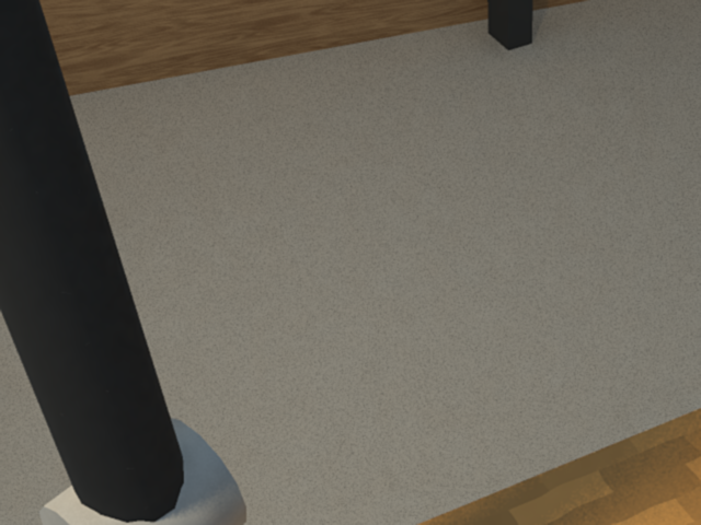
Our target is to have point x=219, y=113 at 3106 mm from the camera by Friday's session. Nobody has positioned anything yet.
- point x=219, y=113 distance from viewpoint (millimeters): 2762
